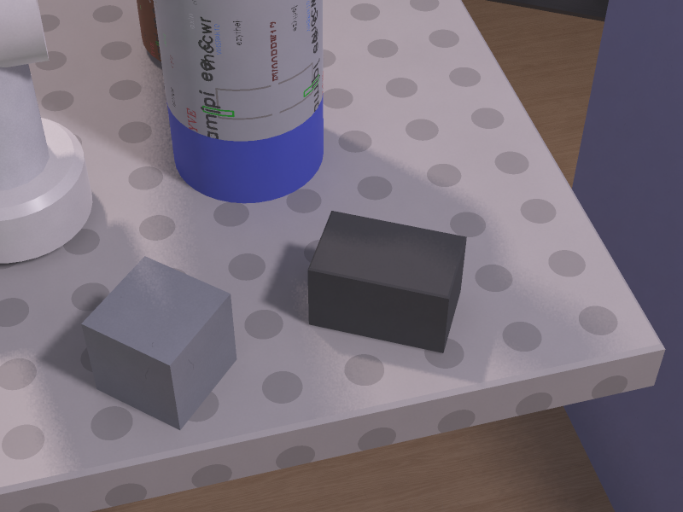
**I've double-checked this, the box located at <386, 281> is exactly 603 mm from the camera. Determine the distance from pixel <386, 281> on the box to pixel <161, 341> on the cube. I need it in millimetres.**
117

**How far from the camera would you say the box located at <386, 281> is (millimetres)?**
603

